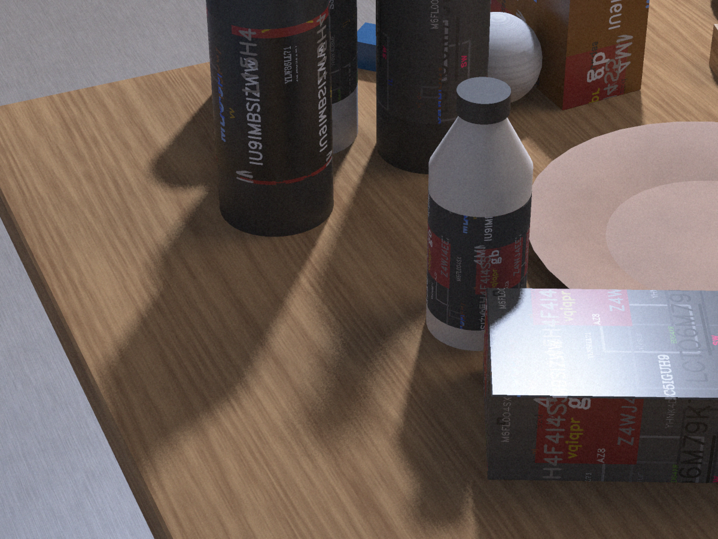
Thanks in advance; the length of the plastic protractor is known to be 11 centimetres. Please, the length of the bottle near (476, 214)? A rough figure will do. 17 centimetres
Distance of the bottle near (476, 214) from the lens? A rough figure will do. 96 centimetres
